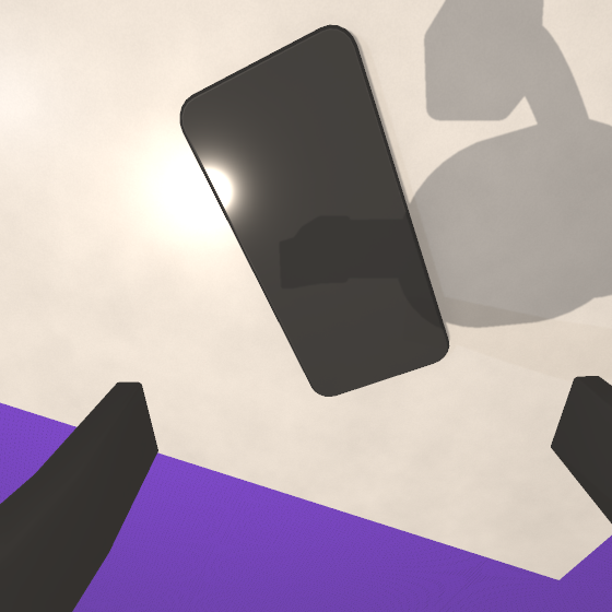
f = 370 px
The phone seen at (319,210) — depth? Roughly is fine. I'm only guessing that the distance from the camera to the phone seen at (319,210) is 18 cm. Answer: The camera is 16 cm from the phone seen at (319,210).
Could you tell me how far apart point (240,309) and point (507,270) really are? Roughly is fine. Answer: Around 13 cm.
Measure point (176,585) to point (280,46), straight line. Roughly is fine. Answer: approx 198 cm
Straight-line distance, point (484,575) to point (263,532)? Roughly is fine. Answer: That's roughly 91 cm.
